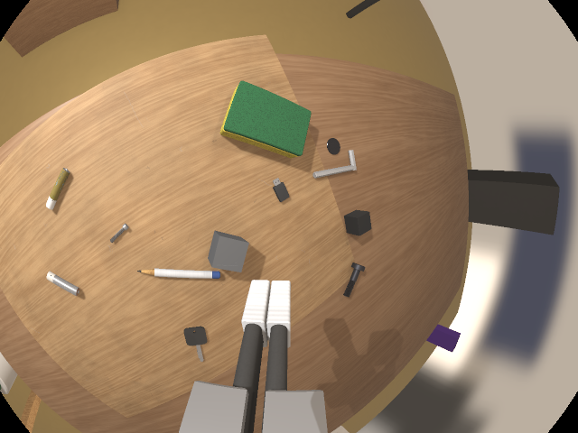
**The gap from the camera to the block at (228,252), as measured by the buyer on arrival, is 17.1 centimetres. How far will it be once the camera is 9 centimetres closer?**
8.1 centimetres.

